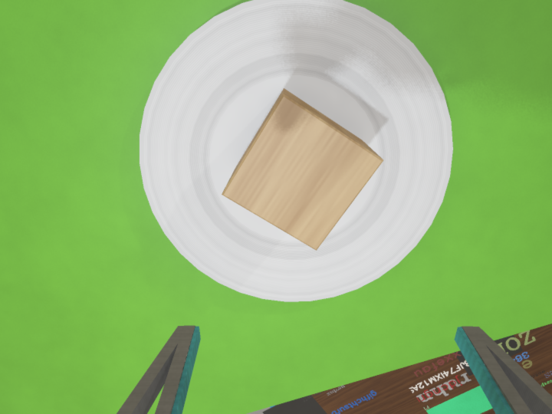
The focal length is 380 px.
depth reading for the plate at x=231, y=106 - 24.8 cm
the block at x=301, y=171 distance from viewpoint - 19.8 cm
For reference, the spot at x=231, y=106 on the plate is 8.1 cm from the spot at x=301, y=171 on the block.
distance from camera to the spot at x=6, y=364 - 33.3 cm
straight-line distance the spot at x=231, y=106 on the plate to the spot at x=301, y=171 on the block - 8.1 cm
